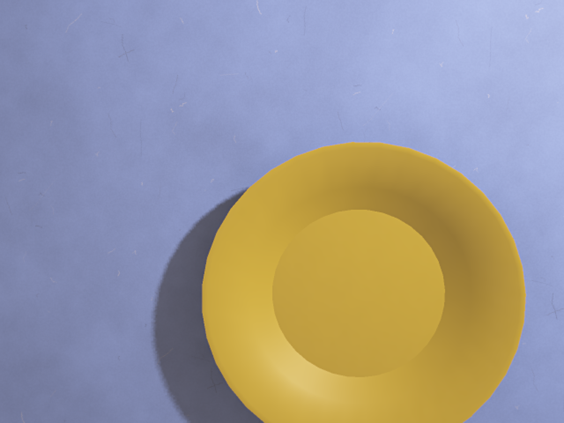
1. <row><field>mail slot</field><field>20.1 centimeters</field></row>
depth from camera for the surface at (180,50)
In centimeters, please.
33.1 centimeters
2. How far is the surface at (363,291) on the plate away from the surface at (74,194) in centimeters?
17 centimeters
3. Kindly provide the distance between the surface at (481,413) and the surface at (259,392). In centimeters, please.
12.5 centimeters
